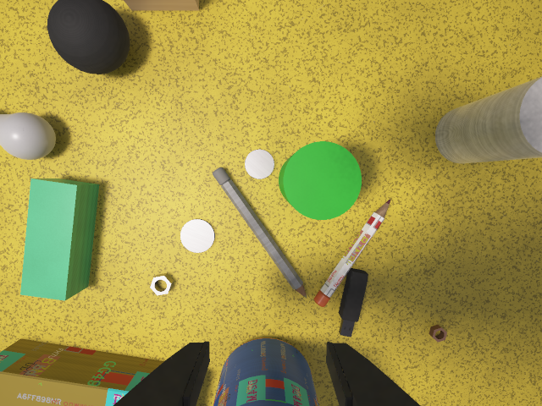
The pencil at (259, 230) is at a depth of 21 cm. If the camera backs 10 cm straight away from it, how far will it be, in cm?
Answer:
31 cm
